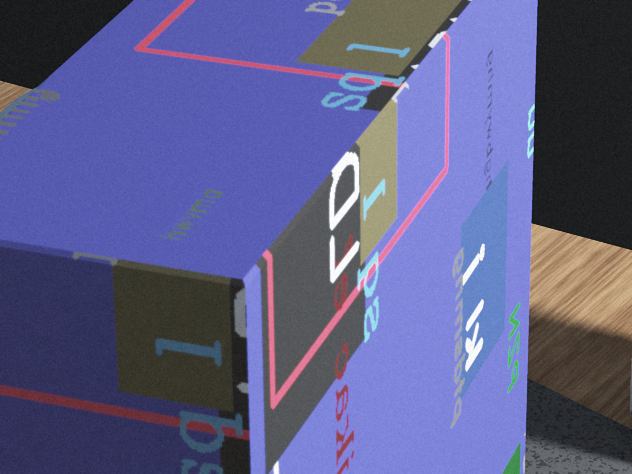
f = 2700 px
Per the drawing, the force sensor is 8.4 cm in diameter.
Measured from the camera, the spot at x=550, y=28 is 116.5 cm away.
